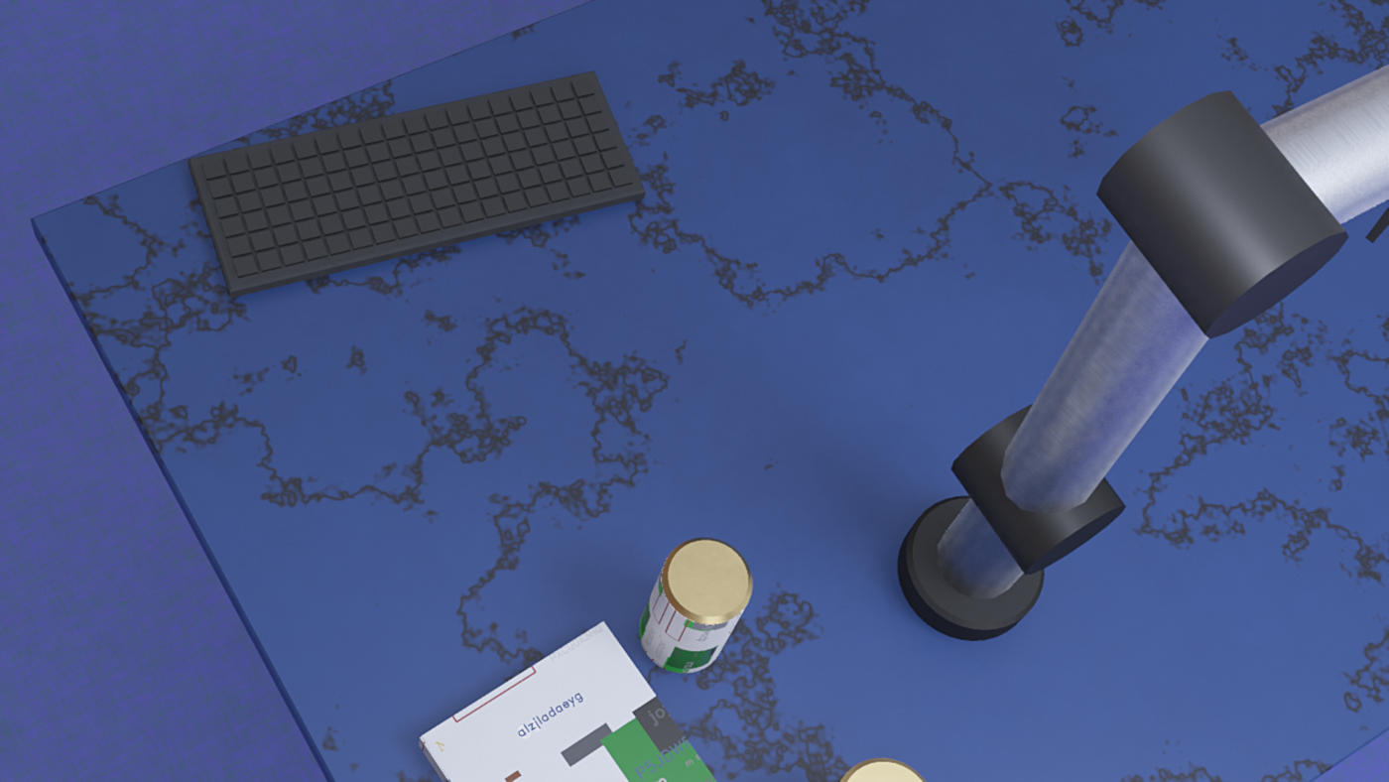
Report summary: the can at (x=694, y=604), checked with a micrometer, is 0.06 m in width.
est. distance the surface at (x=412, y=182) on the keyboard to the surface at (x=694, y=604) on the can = 0.44 m
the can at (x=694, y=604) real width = 0.06 m
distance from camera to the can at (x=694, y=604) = 1.25 m
